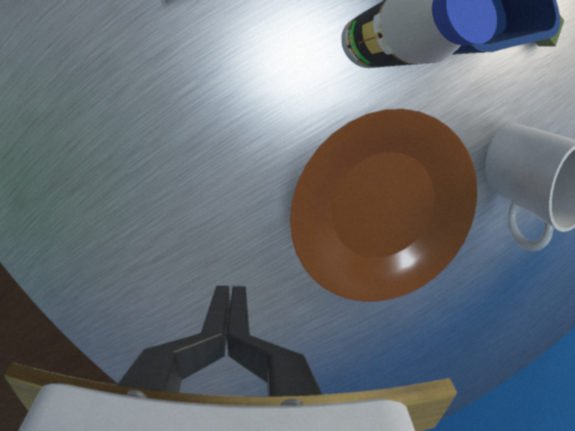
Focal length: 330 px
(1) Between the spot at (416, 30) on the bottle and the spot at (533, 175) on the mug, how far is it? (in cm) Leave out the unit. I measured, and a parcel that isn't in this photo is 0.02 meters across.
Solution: 18.5
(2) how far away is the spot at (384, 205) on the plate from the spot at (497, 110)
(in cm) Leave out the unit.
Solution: 16
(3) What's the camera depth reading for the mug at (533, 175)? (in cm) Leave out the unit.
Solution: 23.4
